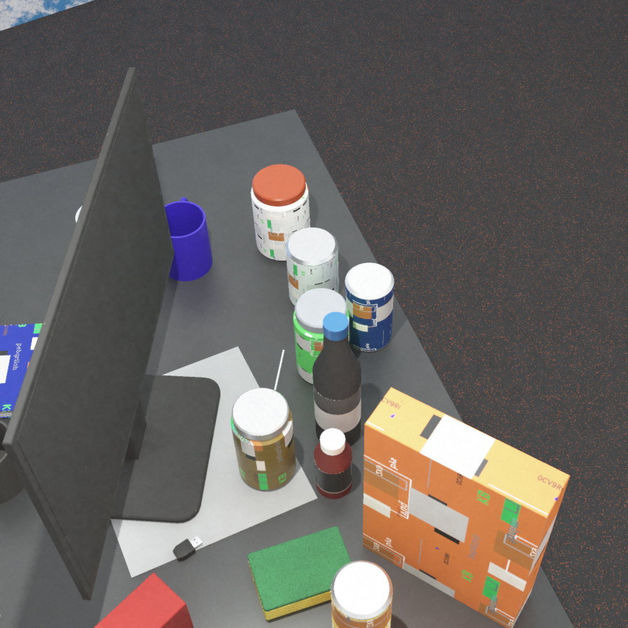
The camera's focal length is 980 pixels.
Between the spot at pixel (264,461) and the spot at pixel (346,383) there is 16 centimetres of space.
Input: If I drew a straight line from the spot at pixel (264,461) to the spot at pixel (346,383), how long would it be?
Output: 16 centimetres.
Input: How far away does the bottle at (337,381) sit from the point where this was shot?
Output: 136 centimetres.
